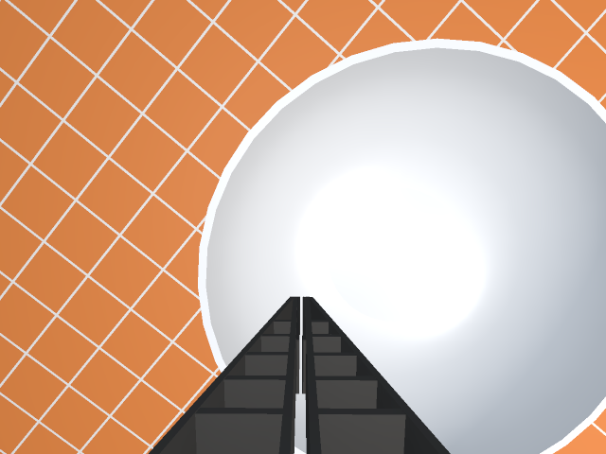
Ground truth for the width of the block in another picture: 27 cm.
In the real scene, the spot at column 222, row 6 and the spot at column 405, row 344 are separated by 19 cm, point to point.
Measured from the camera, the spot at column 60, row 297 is 19.2 cm away.
